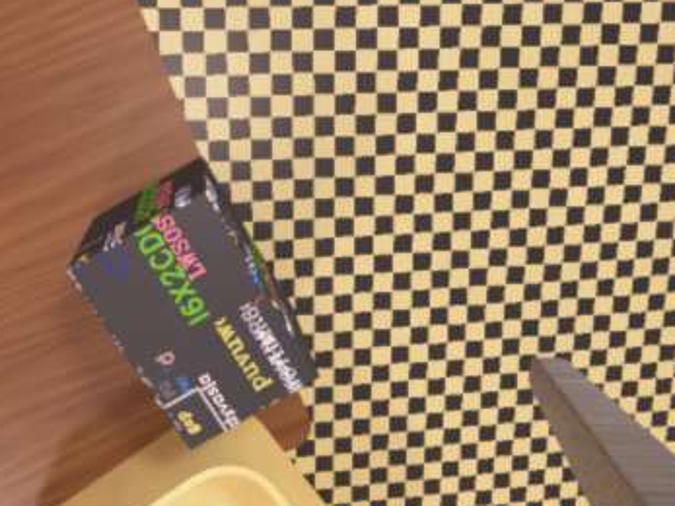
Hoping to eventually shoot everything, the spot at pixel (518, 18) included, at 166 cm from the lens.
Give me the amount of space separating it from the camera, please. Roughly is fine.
around 30 cm

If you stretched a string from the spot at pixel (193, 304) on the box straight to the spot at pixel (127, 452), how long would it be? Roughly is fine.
around 13 cm

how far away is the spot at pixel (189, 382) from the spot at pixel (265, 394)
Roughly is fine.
around 3 cm

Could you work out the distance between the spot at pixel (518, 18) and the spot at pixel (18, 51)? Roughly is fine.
around 21 cm

